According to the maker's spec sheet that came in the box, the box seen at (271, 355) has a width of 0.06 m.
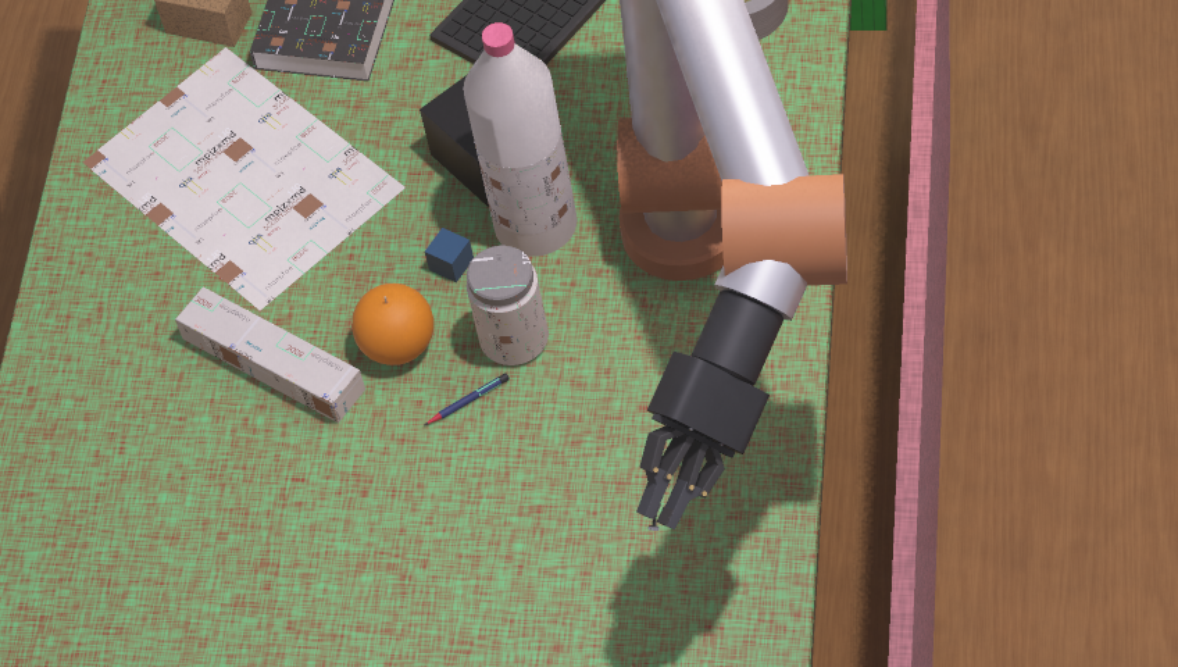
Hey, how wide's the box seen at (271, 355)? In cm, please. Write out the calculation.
Actual span = 6.0 cm (given)
No estimate is needed, so the answer is 6.0 cm.
